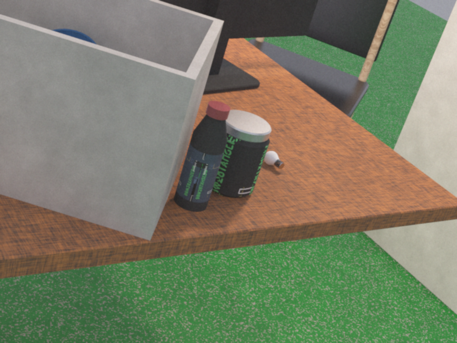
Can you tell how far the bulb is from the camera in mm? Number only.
1247
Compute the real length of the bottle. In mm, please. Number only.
155
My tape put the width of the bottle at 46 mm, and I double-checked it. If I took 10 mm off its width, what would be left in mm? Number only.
36
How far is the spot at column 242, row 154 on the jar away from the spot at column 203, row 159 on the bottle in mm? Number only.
82
